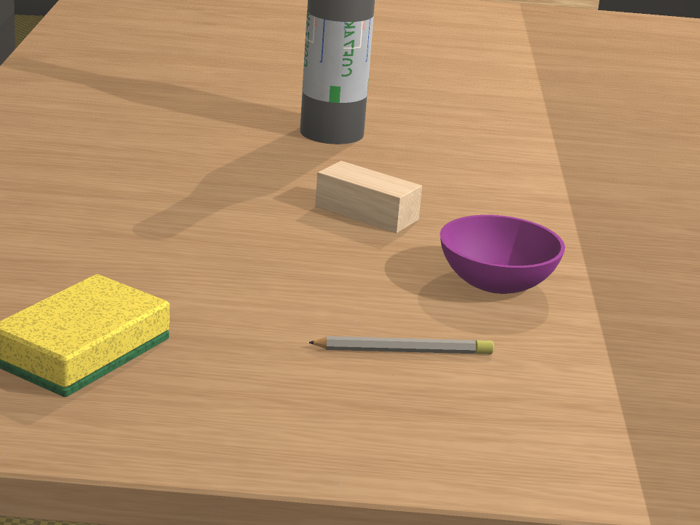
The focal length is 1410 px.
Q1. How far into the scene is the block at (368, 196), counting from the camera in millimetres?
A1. 1120

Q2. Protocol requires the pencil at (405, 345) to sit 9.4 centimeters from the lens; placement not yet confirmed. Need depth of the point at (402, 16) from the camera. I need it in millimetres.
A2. 1694

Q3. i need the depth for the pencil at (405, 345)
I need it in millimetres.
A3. 938

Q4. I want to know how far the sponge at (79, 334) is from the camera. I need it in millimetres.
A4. 875

